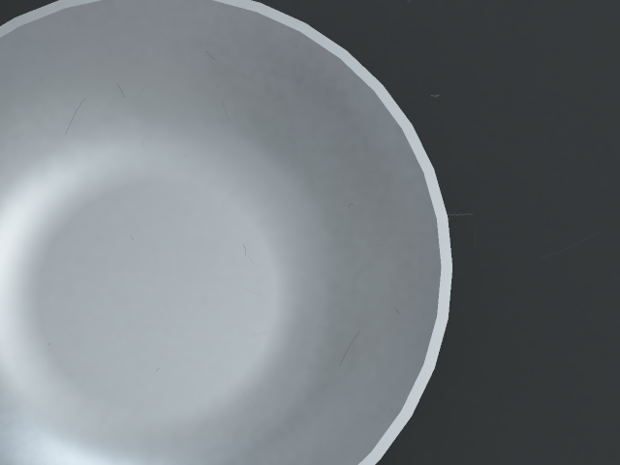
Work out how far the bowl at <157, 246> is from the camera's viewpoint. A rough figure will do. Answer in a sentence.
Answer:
The bowl at <157, 246> sits 51 centimeters from the camera.
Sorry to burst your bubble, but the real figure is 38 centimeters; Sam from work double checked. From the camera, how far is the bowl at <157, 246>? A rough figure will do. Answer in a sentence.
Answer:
The bowl at <157, 246> has a depth from the camera of 38 centimeters.
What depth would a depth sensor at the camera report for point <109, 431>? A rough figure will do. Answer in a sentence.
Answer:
The distance from the camera to point <109, 431> is 37 centimeters.
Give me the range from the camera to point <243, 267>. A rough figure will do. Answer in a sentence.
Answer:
In camera coordinates, point <243, 267> has a depth of 38 centimeters.
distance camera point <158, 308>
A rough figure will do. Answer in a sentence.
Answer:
Along the camera's viewing axis, point <158, 308> is 38 centimeters out.
